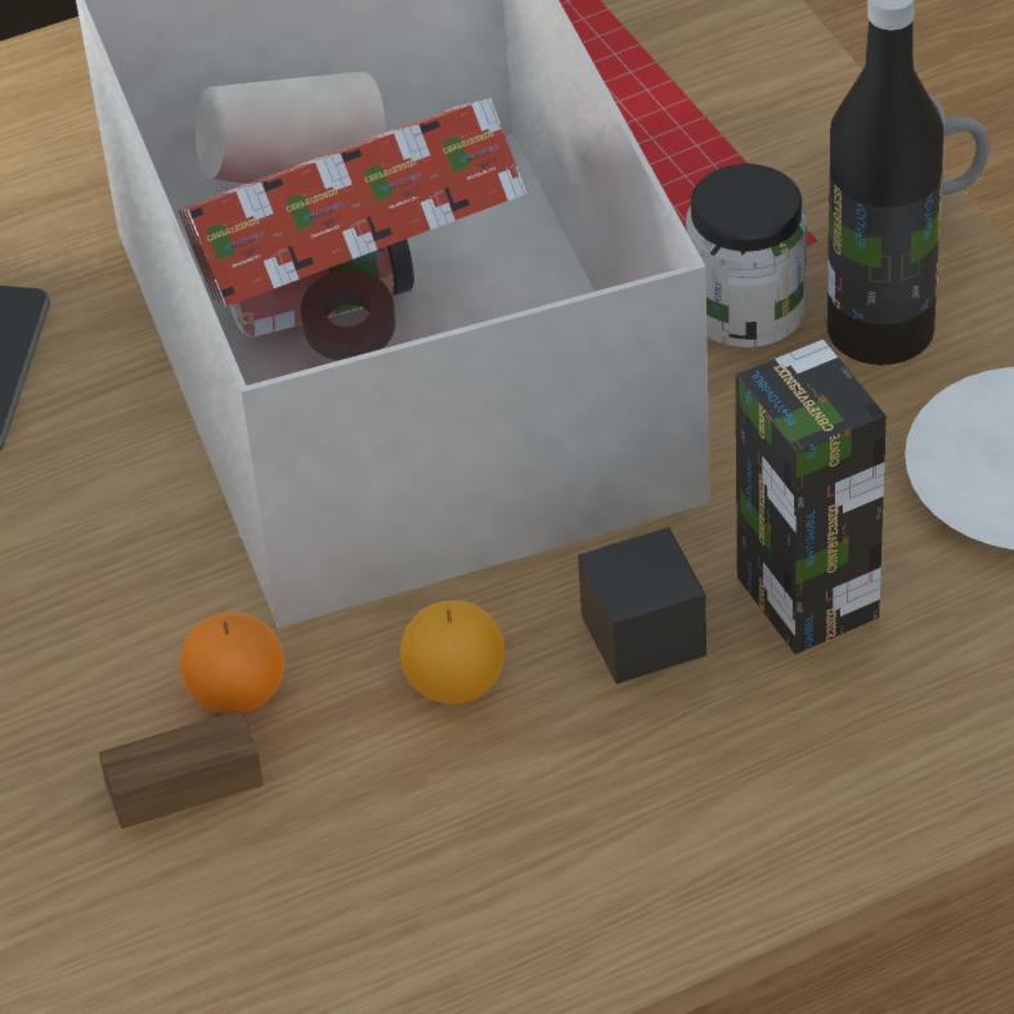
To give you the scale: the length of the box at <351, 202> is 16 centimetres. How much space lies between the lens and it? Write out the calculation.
True span: about 16.0 cm (from the question)
Edges: (197, 259), (507, 143)
Apparent span = sqrt((507 - 197)^2 + (259 - 143)^2) = 331 px
Focal length: about 3630 px
Depth = focal length * true span / apparent span = 3630 * 16.0 / 331 = 175.5 cm
